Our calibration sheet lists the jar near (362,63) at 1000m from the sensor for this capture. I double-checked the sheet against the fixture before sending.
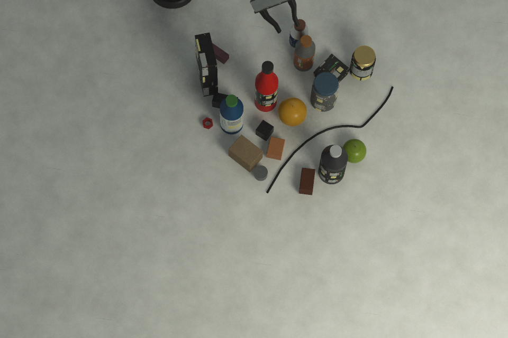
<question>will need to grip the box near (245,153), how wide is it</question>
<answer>Around 0.08m</answer>
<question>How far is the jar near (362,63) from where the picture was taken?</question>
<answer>That 1000m doesn't fit this picture. I'd estimate 3.38m.</answer>
